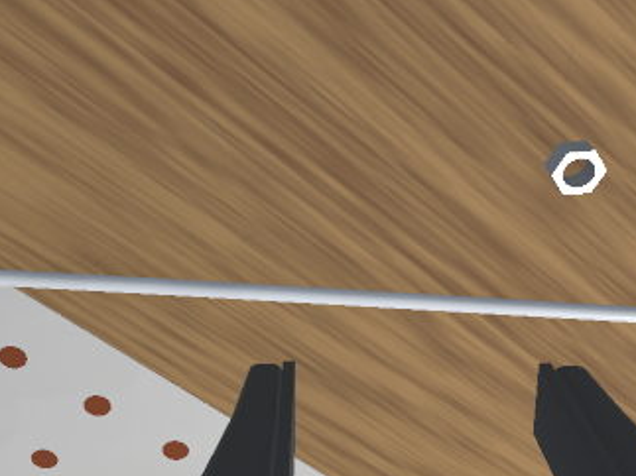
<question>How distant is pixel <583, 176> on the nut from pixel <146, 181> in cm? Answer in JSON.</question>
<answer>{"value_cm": 12.2}</answer>
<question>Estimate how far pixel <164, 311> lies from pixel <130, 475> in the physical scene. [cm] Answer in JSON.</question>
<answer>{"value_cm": 7.3}</answer>
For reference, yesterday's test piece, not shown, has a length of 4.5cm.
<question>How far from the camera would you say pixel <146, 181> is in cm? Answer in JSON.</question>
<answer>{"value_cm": 20.6}</answer>
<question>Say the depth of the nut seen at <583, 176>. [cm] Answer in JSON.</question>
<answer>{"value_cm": 21}</answer>
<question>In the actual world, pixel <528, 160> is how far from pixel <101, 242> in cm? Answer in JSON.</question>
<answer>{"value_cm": 12.4}</answer>
